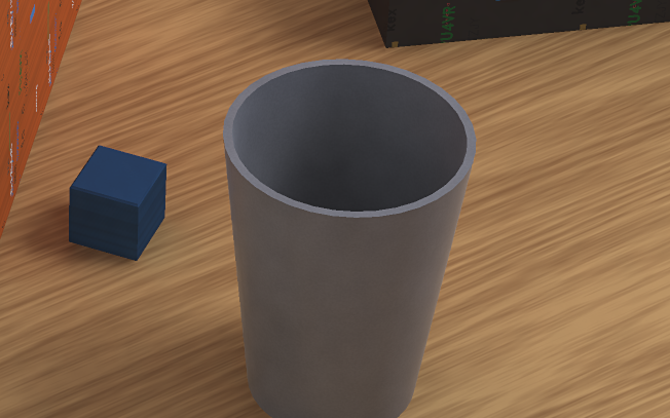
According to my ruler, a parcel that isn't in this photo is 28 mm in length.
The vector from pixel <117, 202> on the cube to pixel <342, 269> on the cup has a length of 139 mm.
